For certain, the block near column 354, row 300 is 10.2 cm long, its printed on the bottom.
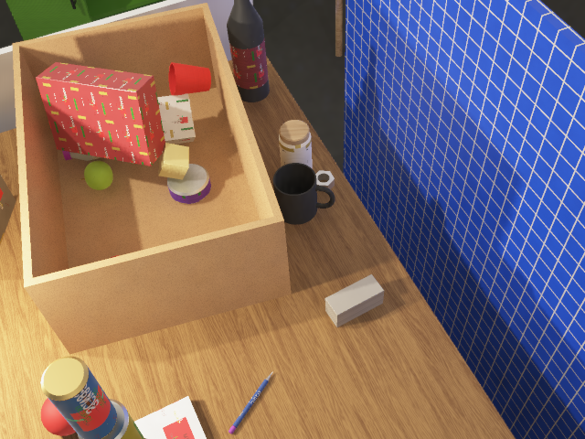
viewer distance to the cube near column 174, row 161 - 131.8 cm.
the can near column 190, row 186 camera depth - 135.3 cm.
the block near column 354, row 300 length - 10.2 cm.
